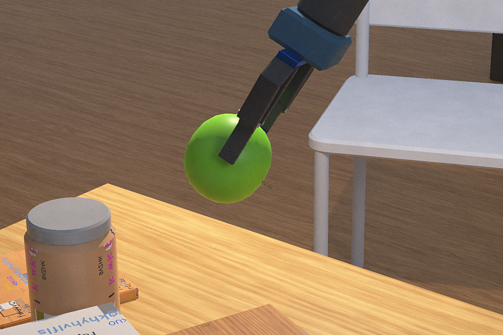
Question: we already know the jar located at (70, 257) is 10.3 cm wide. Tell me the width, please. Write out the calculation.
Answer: Physical size = 10.3 cm (from the question)
So the width is 10.3 cm.
